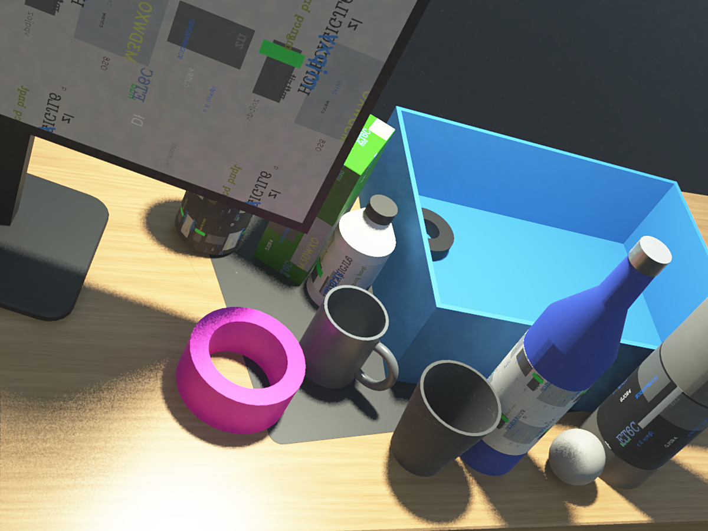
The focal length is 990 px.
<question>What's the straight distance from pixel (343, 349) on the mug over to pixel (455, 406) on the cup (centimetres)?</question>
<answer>12.5 cm</answer>
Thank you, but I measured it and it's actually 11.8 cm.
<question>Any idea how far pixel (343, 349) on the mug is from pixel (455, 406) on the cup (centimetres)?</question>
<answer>11.8 cm</answer>
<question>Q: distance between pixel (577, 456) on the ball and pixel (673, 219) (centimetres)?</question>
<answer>39.1 cm</answer>
